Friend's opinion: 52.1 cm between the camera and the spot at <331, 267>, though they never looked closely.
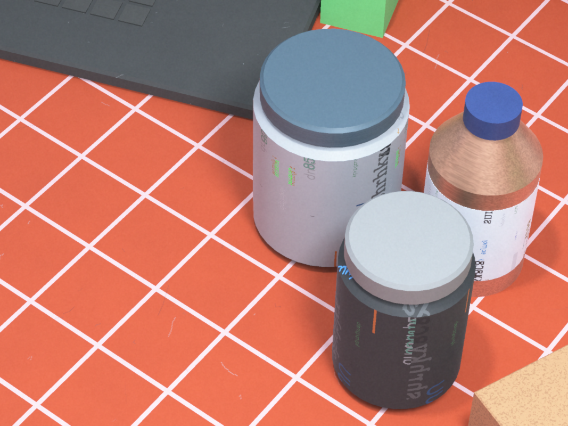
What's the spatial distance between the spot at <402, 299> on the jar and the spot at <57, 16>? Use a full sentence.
Going straight from the spot at <402, 299> on the jar to the spot at <57, 16> covers 36.1 cm.

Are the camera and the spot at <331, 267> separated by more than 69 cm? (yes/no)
Yes

